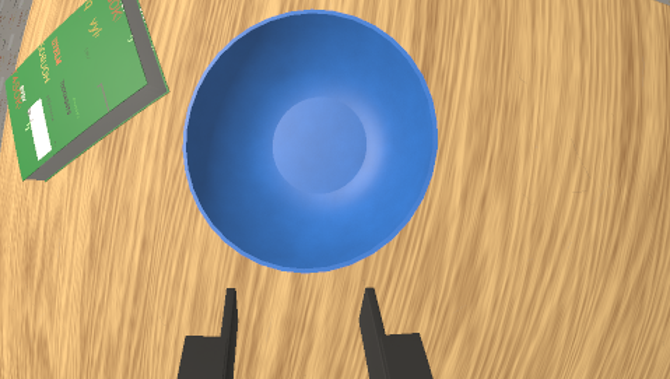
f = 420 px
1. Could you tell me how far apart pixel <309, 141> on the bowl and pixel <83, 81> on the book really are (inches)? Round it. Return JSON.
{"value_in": 9}
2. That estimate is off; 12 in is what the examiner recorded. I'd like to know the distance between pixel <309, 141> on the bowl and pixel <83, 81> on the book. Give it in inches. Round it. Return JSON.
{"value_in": 12}
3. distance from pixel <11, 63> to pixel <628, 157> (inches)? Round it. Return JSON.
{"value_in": 105}
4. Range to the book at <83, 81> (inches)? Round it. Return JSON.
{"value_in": 18}
